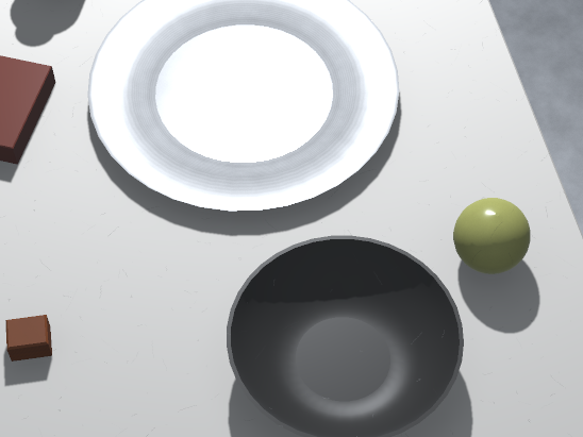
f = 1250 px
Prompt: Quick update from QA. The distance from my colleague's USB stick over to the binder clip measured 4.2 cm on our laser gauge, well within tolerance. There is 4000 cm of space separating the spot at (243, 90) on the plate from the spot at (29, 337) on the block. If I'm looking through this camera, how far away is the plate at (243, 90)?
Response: 103.4 cm

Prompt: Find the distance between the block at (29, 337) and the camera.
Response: 88.6 cm

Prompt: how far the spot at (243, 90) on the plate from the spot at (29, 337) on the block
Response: Roughly 28.2 cm. The 4000 cm figure must have the wrong number or unit.

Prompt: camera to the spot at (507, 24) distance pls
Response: 192.3 cm

